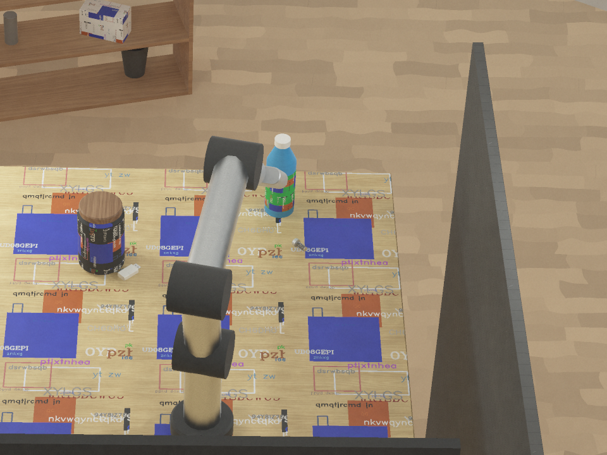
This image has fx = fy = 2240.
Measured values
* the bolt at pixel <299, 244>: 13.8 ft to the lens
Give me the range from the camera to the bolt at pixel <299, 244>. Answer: 13.8 ft from the camera.
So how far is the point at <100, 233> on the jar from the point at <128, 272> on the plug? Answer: 0.4 ft
